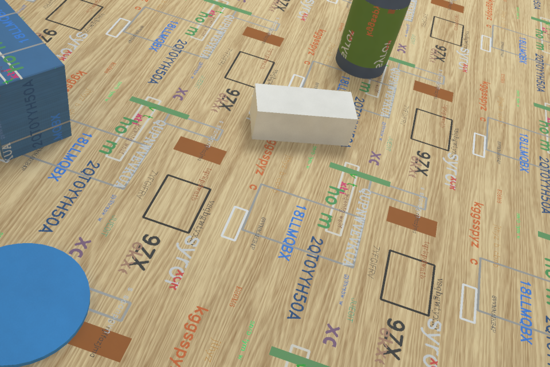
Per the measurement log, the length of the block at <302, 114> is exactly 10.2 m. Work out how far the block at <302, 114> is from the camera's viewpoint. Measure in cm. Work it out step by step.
10.2 m can't be right, so I'll go by the picture.
Real size ≈ 10.2 cm
Edge pixels: (249, 110), (357, 120)
Apparent size = √((357 − 249)² + (120 − 110)²) = 108 px
Focal length ≈ 600 px
Distance = focal length × real size ÷ apparent size = 600 × 10.2 ÷ 108 = 56.7 cm
